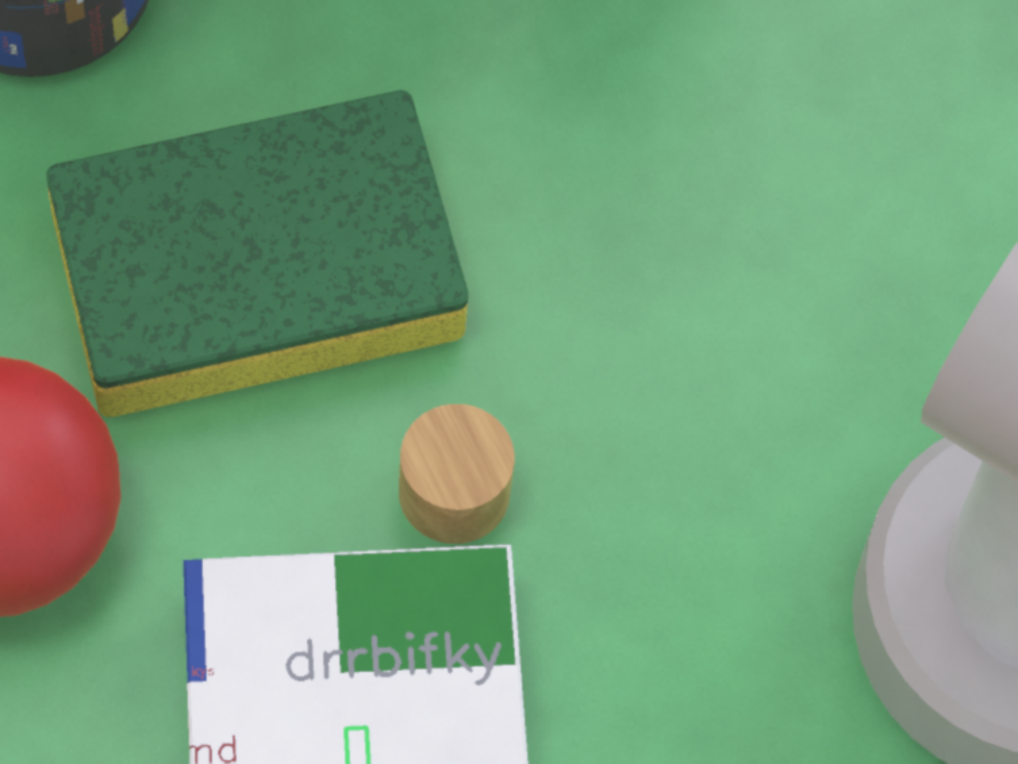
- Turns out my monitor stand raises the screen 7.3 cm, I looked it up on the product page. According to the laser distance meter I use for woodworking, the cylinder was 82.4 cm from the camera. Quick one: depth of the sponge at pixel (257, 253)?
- 84.6 cm
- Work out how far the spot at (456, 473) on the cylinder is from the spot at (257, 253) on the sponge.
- 7.1 cm
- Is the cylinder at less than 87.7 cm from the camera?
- yep
